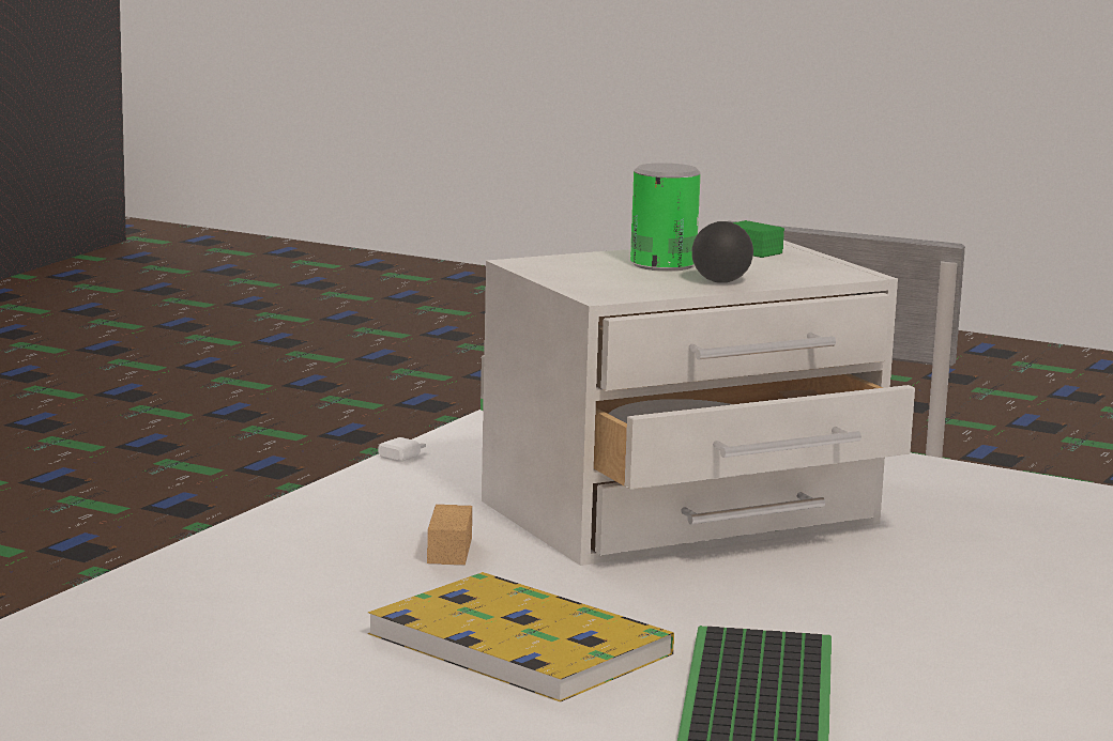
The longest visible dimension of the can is 12 centimetres.
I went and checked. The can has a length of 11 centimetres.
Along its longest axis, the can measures 11 centimetres.
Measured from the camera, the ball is 232 centimetres away.
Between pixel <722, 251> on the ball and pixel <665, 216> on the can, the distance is 9 centimetres.
